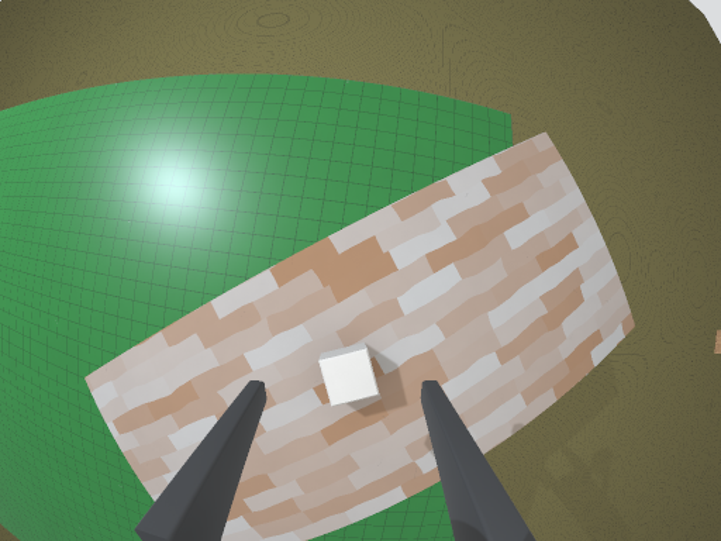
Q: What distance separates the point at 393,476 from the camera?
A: Somewhere near 27.8 cm.
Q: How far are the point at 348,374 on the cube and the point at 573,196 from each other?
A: It's about 31.3 cm.
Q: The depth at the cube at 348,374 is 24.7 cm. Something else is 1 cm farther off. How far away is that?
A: That comes to 25.7 cm.
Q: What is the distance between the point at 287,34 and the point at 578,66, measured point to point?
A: I get 144.1 cm.
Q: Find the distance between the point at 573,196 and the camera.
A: The camera is 31.8 cm from the point at 573,196.
